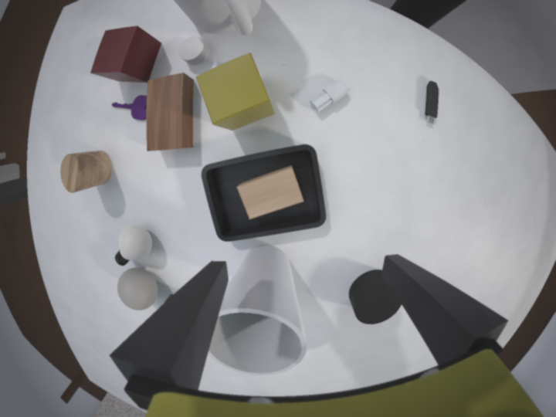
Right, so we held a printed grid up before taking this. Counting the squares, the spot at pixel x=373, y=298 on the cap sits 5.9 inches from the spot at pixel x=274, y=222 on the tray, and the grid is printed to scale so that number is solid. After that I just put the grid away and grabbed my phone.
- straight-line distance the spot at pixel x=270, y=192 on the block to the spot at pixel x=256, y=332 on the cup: 5.5 inches.
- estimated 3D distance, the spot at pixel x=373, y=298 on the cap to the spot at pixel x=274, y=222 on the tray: 5.9 inches.
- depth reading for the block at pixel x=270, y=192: 8.4 inches.
